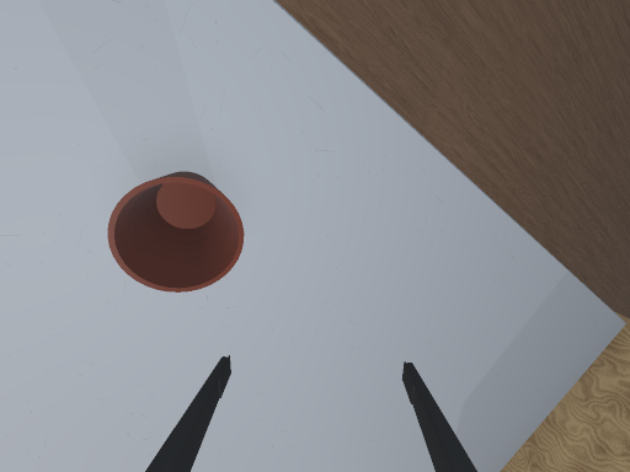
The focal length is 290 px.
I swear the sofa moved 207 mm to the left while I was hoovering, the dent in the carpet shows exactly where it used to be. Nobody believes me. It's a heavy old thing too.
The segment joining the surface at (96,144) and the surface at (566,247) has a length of 2434 mm.
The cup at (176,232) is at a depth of 228 mm.
